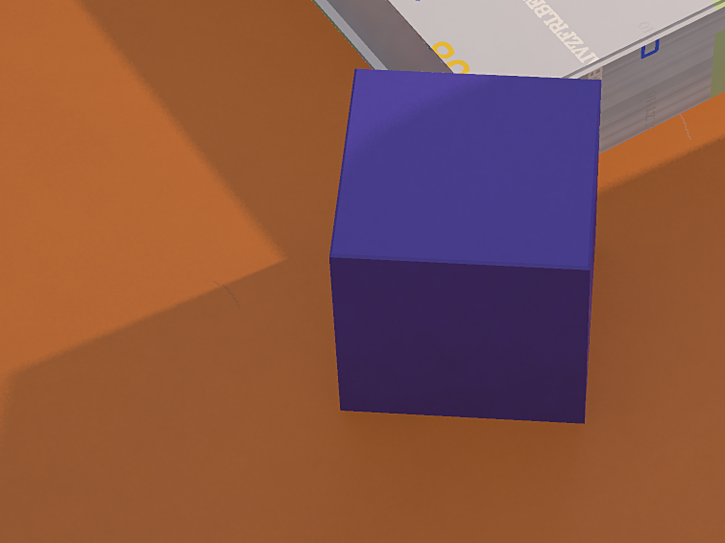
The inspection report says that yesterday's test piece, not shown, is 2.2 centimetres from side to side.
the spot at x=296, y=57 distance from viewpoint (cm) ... 57.1
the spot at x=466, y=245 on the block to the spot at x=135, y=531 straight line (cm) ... 7.8
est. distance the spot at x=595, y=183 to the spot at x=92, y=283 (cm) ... 10.1
